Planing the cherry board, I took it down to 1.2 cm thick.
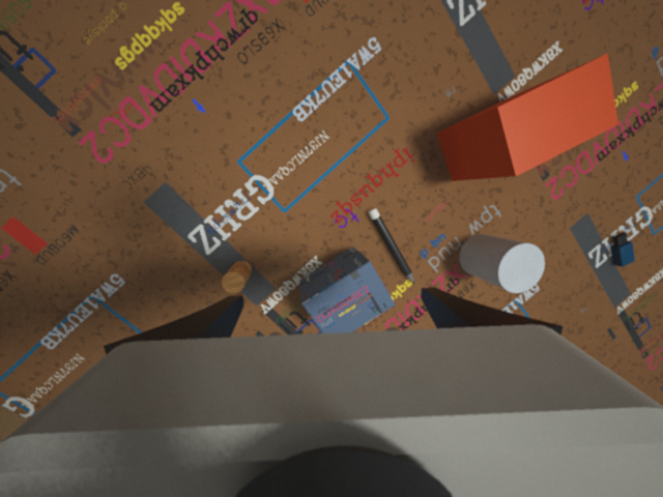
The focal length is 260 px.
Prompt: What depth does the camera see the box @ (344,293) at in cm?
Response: around 20.3 cm

